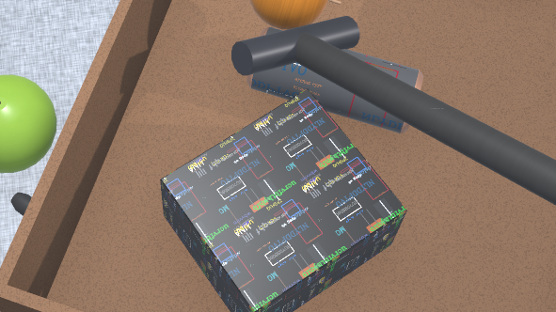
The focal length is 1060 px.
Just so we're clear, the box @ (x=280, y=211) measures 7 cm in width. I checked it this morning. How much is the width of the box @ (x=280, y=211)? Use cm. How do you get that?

True span = 7.0 cm, as given
There's nothing to calculate: the width is 7.0 cm.
